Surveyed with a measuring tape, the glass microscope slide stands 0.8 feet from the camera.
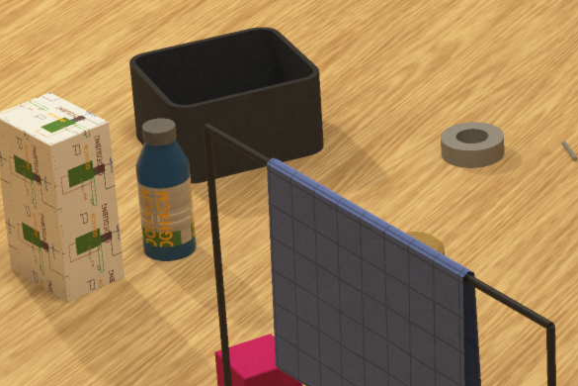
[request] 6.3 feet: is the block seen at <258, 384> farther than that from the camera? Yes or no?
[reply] yes
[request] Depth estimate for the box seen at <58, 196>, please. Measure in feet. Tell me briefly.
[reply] The camera is 8.1 feet from the box seen at <58, 196>.
